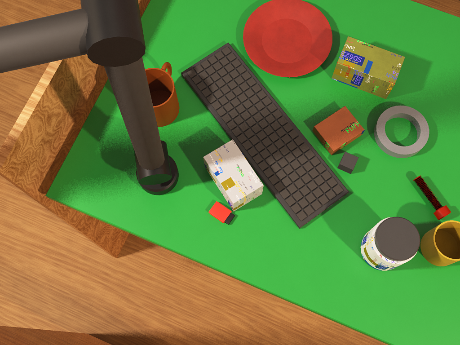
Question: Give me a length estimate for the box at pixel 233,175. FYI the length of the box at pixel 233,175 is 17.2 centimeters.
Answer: 17.2 centimeters

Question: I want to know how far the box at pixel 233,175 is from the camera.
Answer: 154 centimeters

